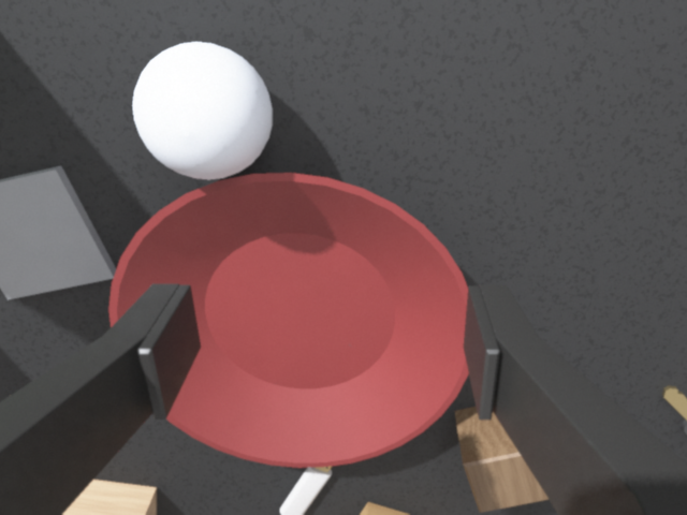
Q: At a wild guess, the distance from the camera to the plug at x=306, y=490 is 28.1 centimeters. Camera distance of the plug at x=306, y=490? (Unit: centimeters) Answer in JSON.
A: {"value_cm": 30}
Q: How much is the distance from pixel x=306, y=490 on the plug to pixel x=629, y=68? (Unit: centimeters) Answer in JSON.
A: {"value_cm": 24.9}
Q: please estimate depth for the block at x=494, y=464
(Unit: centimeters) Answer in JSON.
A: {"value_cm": 24.3}
